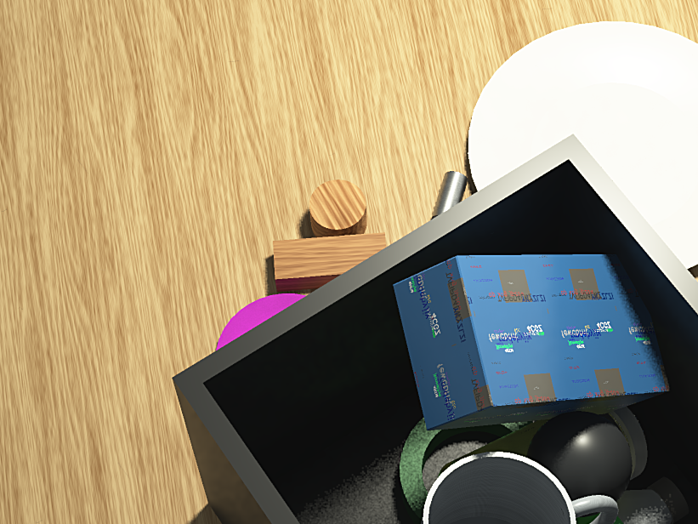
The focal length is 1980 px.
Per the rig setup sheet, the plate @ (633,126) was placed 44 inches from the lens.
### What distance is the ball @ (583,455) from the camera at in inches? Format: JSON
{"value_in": 35.3}

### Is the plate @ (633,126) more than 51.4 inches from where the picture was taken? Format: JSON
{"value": false}

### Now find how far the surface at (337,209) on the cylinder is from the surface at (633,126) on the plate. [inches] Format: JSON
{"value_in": 7}

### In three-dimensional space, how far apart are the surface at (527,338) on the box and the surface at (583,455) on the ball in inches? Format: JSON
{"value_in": 2.5}

